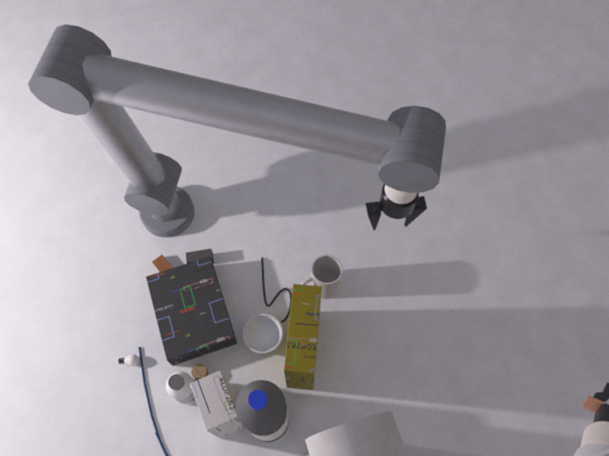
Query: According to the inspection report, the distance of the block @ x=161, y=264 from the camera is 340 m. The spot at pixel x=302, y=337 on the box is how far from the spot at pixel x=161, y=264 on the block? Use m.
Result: My estimate is 0.433 m.
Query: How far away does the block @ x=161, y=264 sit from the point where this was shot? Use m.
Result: I think there's been a mix-up: it looks like 1.341 m, not 340 m.
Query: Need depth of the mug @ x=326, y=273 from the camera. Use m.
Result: Close to 1.345 m.
